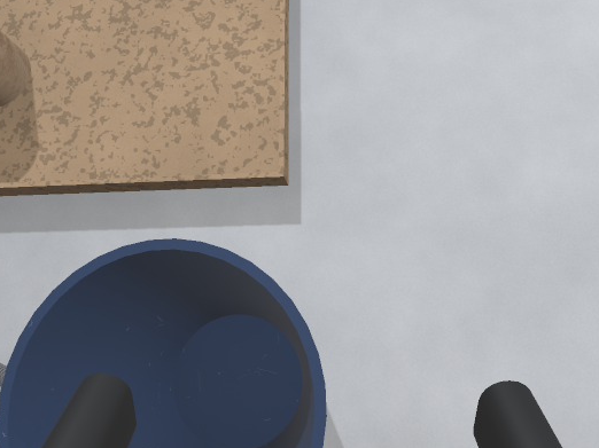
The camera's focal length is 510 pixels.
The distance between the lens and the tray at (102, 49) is 258 mm.
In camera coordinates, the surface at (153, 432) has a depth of 190 mm.
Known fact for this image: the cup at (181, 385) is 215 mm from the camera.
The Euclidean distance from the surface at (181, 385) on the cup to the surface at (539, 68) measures 211 mm.
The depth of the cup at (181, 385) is 215 mm.
